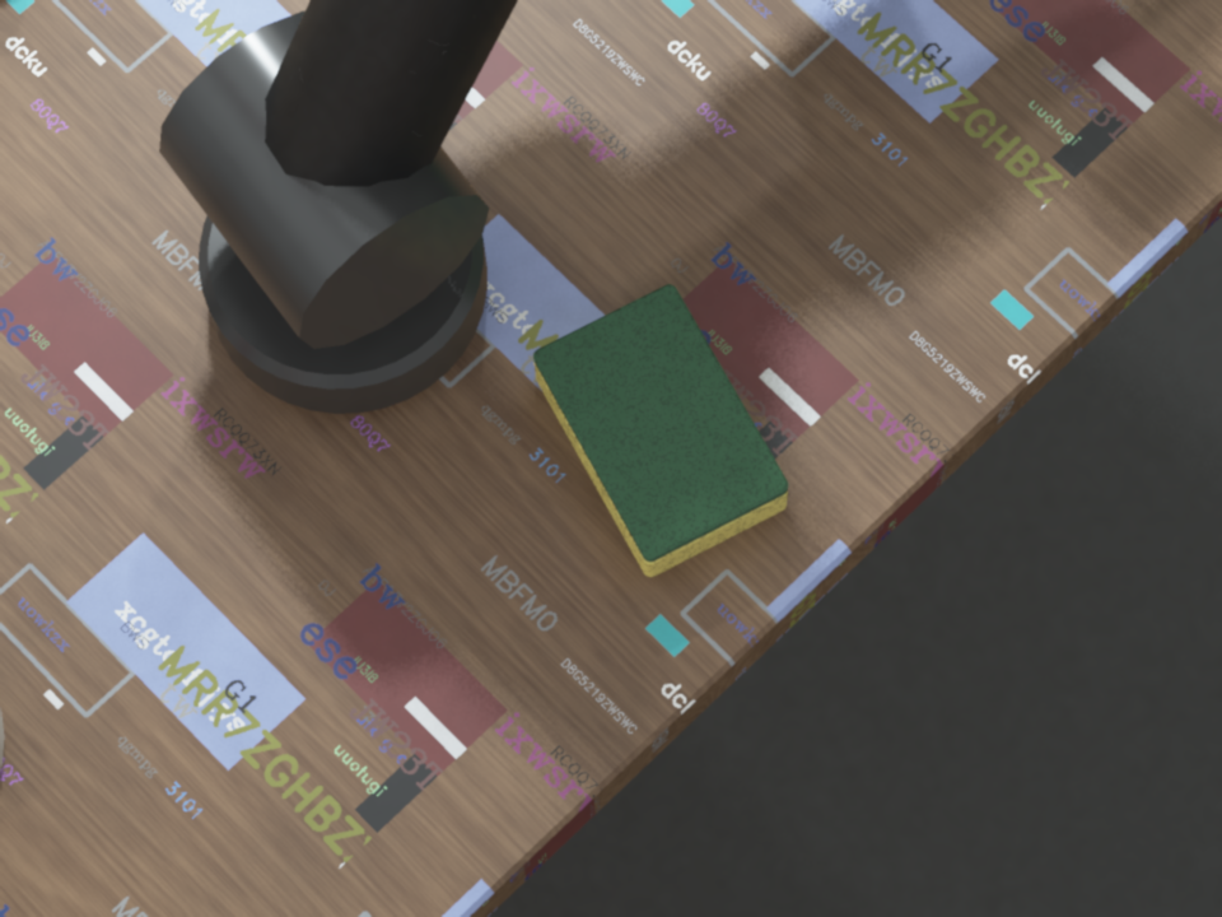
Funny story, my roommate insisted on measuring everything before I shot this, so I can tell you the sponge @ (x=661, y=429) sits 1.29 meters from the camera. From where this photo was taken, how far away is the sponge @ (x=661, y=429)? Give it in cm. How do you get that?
Distance from the camera ≈ 129.0 cm (as stated)
No estimate is needed, so the answer is 129.0 cm.
